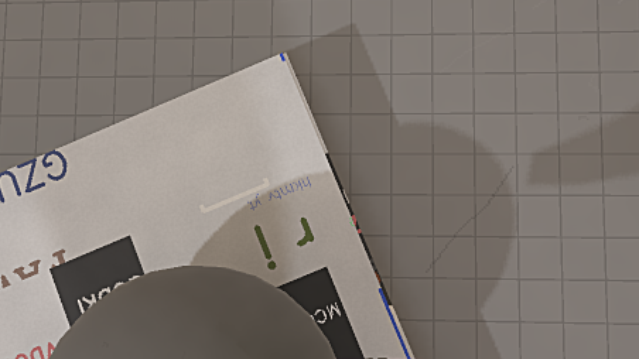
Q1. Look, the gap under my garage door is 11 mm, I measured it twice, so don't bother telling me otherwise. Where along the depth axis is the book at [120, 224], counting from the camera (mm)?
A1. About 178 mm from the camera.

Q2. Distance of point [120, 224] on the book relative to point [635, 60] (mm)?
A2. Close to 167 mm.

